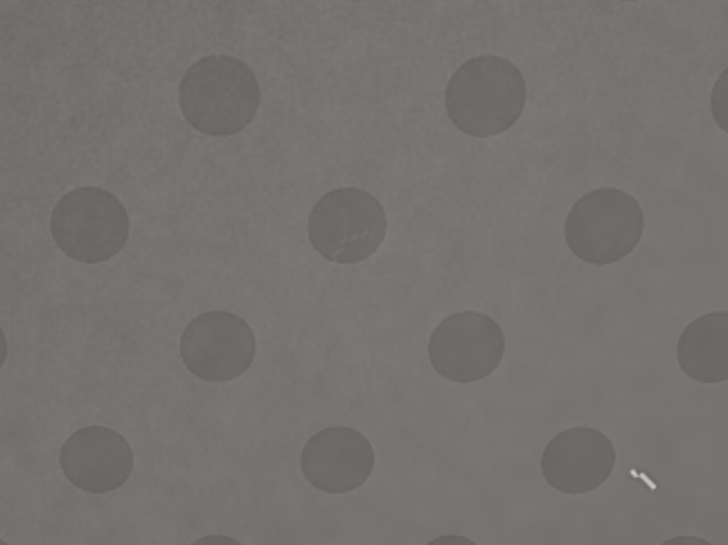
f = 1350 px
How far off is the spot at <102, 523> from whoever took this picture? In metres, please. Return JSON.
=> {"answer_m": 0.221}
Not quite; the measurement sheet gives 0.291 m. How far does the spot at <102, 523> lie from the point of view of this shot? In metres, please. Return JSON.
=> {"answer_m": 0.291}
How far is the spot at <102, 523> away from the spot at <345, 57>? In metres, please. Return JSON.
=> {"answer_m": 0.113}
